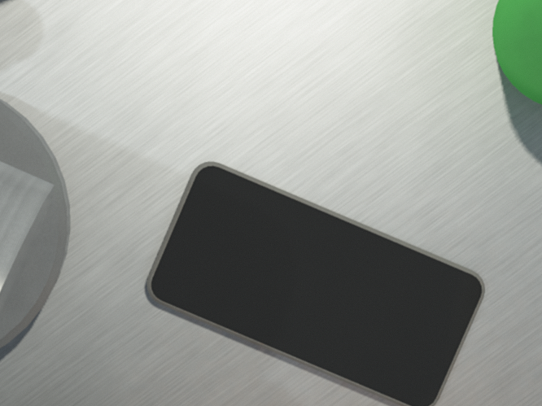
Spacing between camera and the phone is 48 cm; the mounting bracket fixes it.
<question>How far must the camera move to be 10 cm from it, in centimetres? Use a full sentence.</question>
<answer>It works out to 38 cm.</answer>
